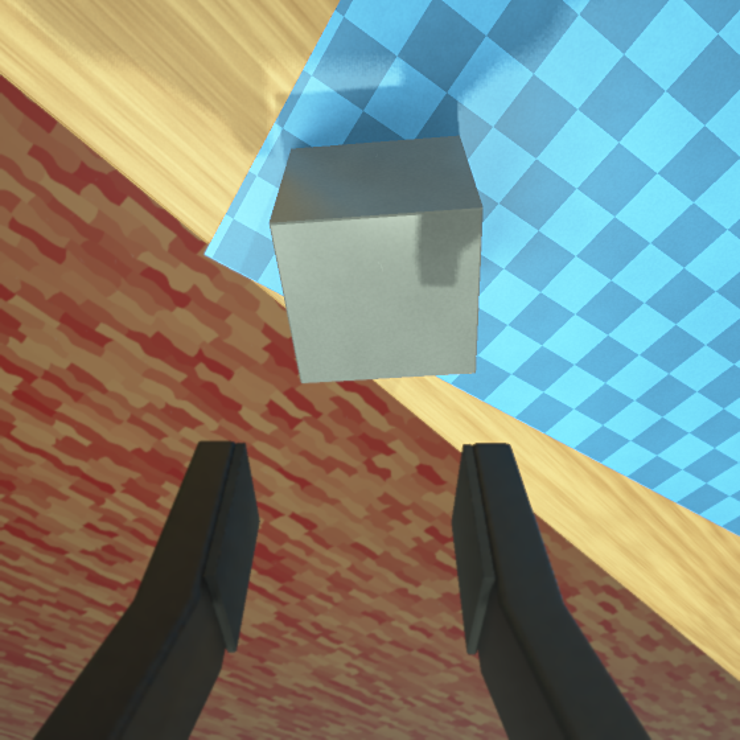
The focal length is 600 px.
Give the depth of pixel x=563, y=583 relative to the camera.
149.6 cm

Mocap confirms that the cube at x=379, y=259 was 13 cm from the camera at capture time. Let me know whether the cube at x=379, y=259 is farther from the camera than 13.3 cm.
No

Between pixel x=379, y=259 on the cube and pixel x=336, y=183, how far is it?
2.3 cm

